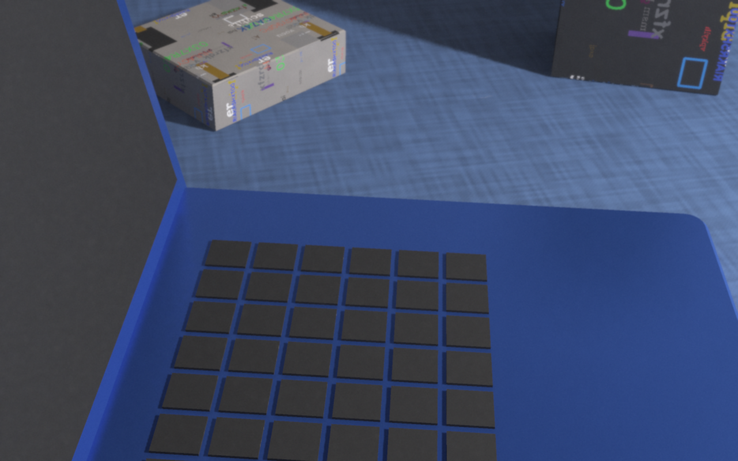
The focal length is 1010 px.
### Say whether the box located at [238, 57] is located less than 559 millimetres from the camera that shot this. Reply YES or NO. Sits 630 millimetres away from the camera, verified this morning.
NO

